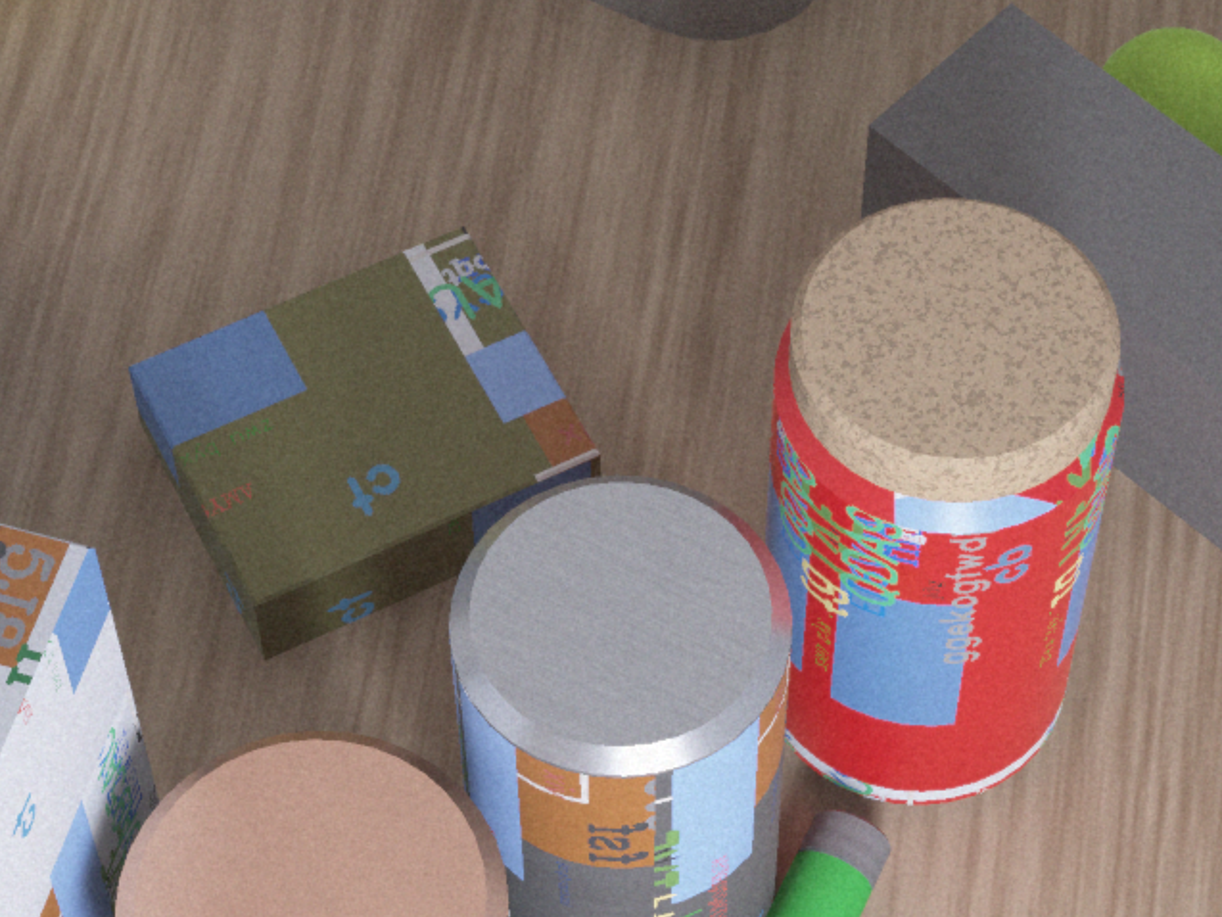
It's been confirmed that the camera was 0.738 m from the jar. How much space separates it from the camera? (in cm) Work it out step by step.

Distance from the camera = 73.8 cm (given)
So the depth is 73.8 cm.
